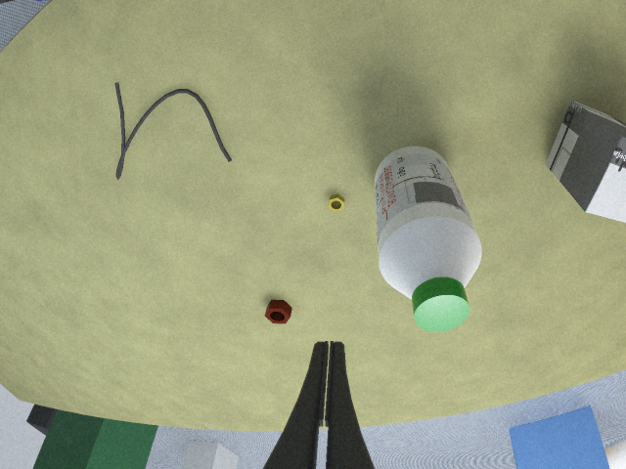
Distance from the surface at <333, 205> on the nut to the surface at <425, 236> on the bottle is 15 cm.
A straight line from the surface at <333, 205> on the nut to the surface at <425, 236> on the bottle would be 15 cm long.
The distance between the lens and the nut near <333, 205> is 35.8 cm.
